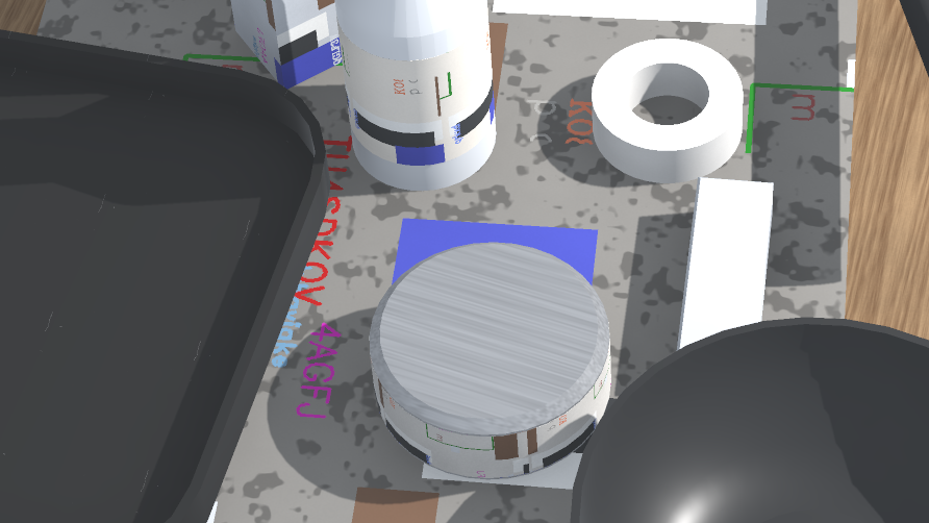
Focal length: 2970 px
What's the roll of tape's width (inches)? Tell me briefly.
Approximately 2.2 inches.

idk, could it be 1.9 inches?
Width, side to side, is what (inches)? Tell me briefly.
Maybe 2.2 inches.

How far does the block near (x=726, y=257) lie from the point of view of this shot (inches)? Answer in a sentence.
It's about 42.4 inches away.

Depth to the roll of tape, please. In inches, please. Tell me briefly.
44.1 inches.

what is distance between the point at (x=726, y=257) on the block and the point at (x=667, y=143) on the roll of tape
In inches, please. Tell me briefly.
roughly 2.4 inches

